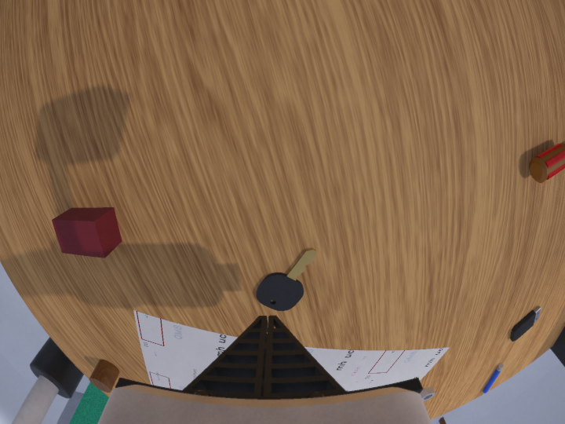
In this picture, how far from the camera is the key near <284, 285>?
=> Roughly 15.4 centimetres
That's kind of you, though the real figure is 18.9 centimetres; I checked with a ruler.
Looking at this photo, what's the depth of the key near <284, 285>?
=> 18.9 centimetres
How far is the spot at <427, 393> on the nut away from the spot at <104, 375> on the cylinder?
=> Roughly 45.5 centimetres
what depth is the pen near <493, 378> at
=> Roughly 29.6 centimetres
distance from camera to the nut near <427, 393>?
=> Roughly 27.1 centimetres
